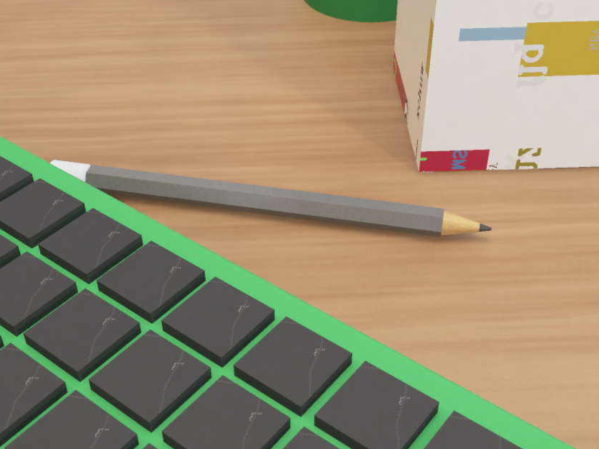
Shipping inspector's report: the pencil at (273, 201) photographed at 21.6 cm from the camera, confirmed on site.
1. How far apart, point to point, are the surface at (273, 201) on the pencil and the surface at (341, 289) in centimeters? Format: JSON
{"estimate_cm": 3.2}
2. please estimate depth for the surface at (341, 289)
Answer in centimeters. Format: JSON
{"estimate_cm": 19.9}
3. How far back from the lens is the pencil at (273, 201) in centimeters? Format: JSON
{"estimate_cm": 21.6}
